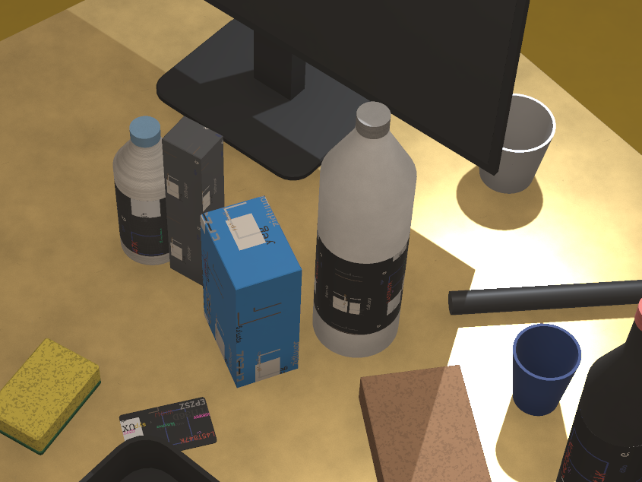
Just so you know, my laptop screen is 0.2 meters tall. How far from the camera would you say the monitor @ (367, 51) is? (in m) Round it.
1.6 meters.
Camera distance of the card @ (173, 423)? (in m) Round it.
1.6 meters.
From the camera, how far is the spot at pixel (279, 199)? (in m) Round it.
1.7 meters.
